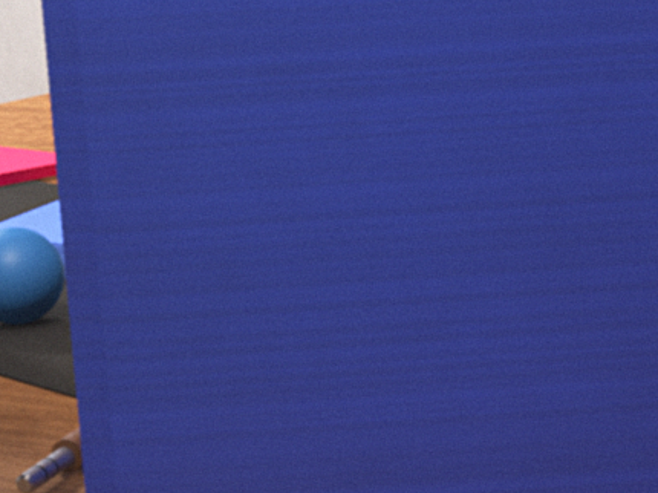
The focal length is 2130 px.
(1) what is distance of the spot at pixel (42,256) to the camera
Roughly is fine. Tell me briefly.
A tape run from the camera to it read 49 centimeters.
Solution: 49 centimeters from the camera.
